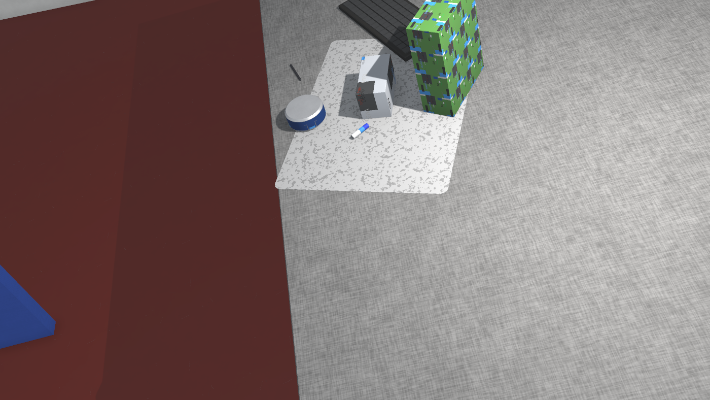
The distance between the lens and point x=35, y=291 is 2.78m.
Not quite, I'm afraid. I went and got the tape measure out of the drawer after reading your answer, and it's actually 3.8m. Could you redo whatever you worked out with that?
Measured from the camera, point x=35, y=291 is 3.8m away.
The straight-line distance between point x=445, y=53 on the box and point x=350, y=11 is 0.67m.
